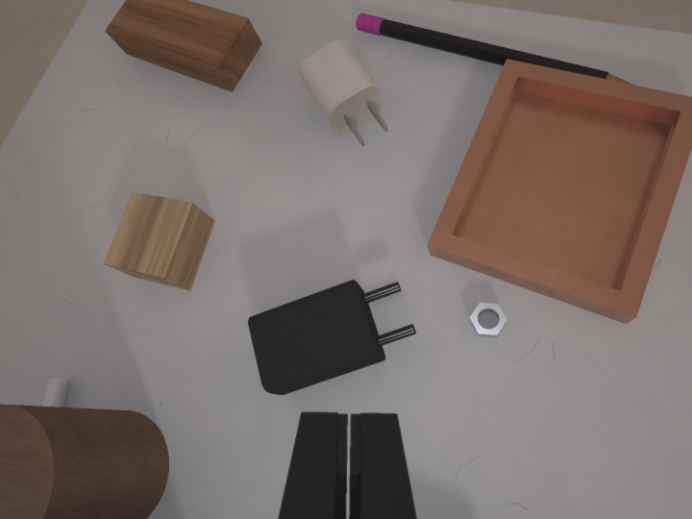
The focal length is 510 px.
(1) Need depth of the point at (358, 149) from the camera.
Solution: approximately 25.2 cm
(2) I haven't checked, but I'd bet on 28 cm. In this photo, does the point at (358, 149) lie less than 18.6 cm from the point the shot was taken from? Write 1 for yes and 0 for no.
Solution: 0
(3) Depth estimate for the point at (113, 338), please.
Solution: approximately 25.1 cm
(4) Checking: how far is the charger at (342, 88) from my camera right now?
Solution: approximately 23.3 cm
